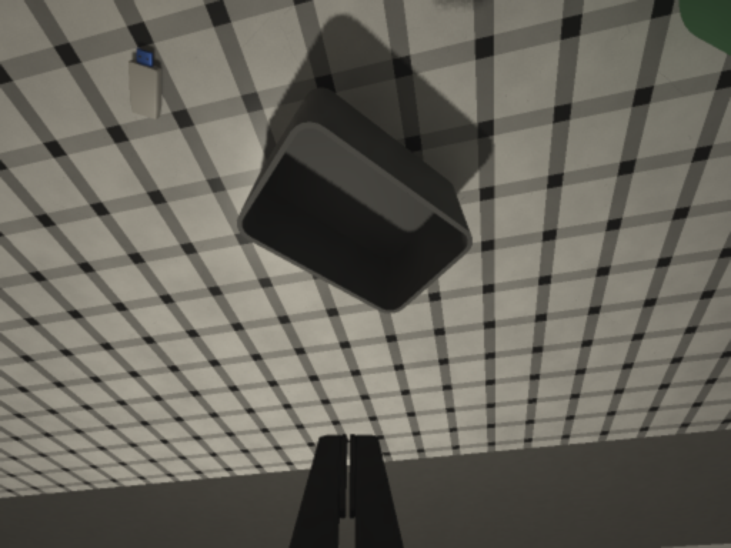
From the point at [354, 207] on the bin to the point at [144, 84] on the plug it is 138 mm.
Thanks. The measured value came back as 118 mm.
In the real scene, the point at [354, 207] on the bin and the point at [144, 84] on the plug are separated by 118 mm, point to point.
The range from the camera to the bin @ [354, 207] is 226 mm.
